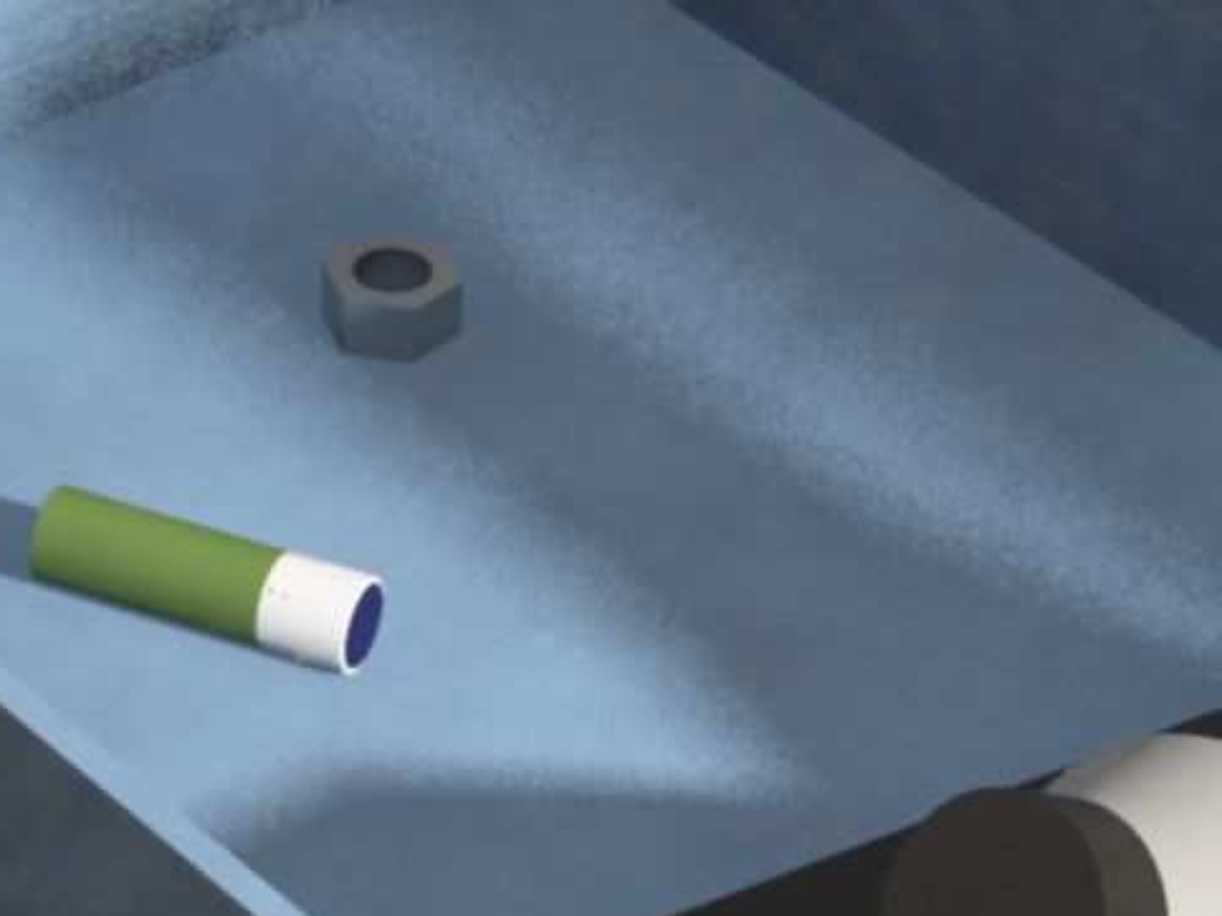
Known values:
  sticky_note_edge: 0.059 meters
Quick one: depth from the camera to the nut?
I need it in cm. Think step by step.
Real span ≈ 2.1 cm
Edges: (322, 298), (461, 298)
Apparent span = 461 − 322 = 139 px
Focal length ≈ 5640 px
Depth = focal length × real span / apparent span = 5640 × 2.1 / 139 = 85.2 cm
